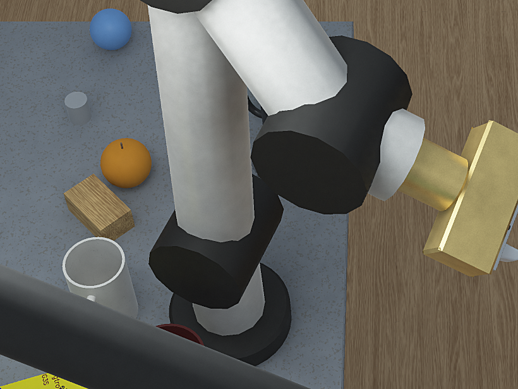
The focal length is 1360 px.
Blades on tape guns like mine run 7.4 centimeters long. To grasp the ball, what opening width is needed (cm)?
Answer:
6
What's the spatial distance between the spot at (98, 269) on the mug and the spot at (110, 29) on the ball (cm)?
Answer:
39
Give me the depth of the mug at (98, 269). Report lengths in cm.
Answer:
160
